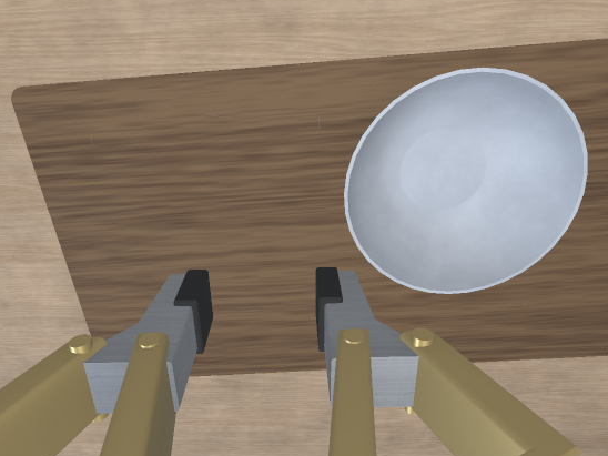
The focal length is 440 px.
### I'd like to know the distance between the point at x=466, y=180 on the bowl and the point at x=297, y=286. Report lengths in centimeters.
20.1

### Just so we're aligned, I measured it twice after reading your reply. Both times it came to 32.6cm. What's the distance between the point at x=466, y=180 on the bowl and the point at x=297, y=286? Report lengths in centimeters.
32.6

